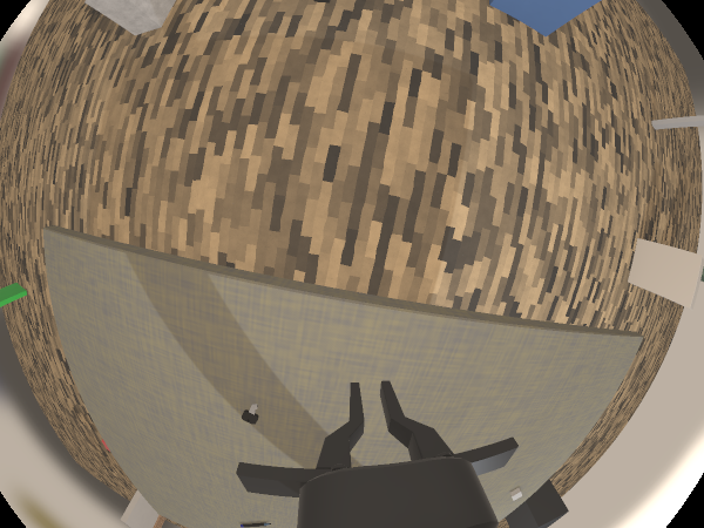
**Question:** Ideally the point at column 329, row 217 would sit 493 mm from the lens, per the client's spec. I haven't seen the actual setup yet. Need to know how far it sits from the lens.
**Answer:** Approximately 927 mm

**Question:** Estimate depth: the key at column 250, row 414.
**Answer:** Approximately 261 mm

